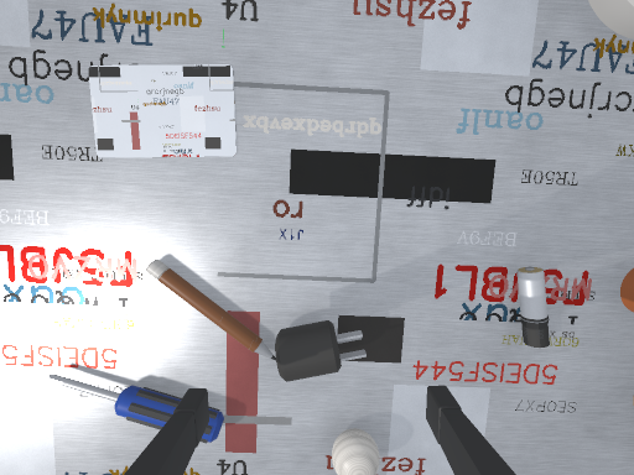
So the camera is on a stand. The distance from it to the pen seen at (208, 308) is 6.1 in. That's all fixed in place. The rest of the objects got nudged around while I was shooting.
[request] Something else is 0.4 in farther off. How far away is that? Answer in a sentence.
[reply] That comes to 6.5 in.
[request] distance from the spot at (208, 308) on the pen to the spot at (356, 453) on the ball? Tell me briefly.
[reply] 4 in
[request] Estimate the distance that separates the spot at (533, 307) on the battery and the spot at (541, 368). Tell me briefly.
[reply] Straight line: 1.7 in.
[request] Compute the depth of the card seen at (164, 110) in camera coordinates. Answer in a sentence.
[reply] That's 5.9 in.
